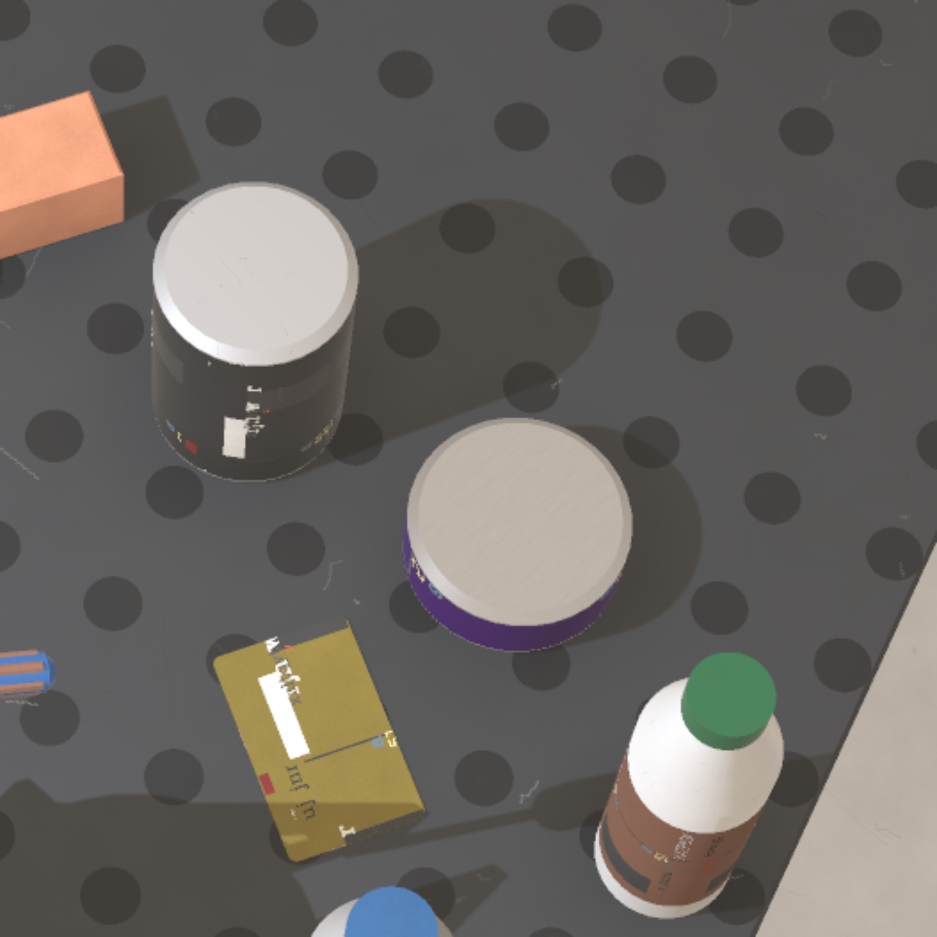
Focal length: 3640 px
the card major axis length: 0.3 feet
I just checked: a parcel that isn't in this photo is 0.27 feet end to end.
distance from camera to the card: 4.5 feet
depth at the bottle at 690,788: 4 feet
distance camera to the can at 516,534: 4.5 feet
